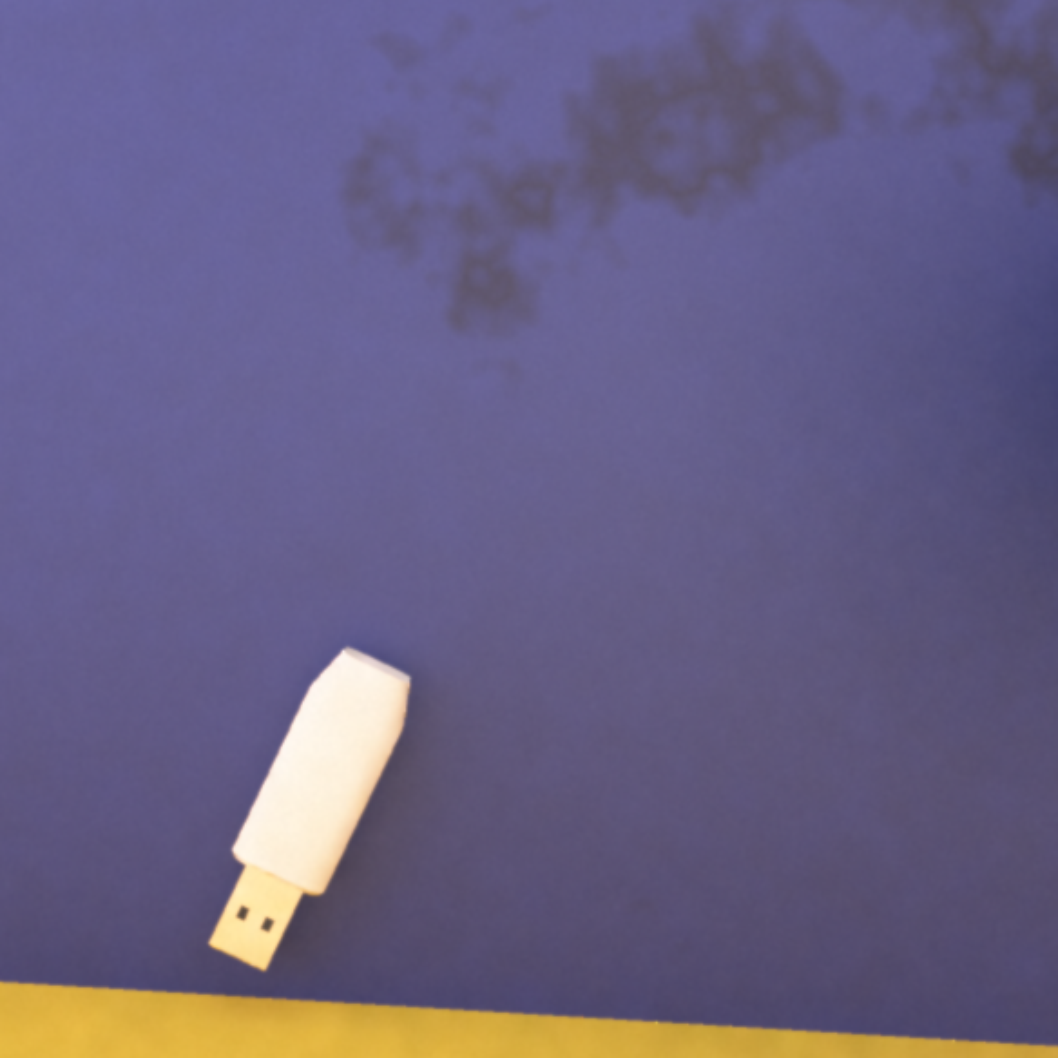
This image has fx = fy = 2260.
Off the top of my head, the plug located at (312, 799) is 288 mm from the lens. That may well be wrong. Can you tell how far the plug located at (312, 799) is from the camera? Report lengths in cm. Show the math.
Real span ~ 4.3 cm
Edge pixels: (236, 957), (378, 662)
Apparent span = sqrt((378 - 236)**2 + (957 - 662)**2) = 327 px
Distance from the camera = focal length * real span / apparent span = 2260 * 4.3 / 327 = 29.7 cm
